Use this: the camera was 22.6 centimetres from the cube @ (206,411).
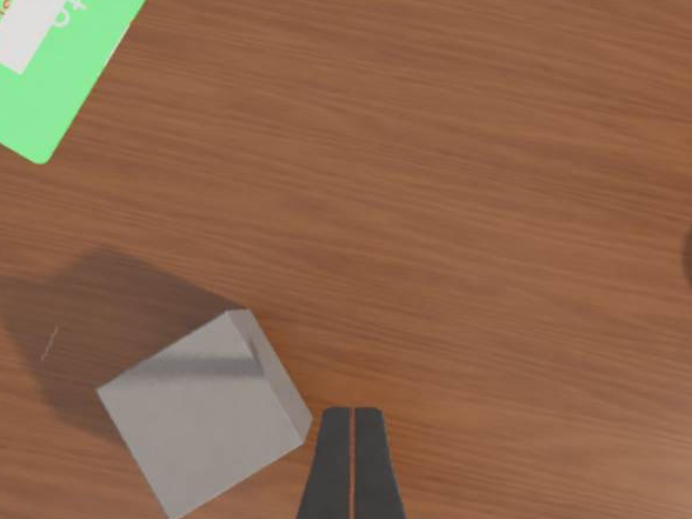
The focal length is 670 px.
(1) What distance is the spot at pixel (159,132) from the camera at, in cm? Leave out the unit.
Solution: 28.5
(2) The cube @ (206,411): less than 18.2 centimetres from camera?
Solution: No.
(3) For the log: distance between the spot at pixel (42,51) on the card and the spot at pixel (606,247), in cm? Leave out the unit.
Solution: 25.2
